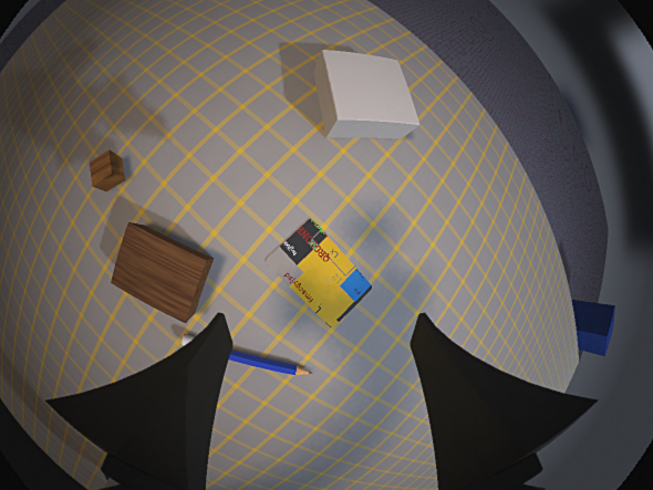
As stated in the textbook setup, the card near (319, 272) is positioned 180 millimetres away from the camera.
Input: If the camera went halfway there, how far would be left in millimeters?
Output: 90
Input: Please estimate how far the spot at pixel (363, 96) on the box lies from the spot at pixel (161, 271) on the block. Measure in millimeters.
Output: 191
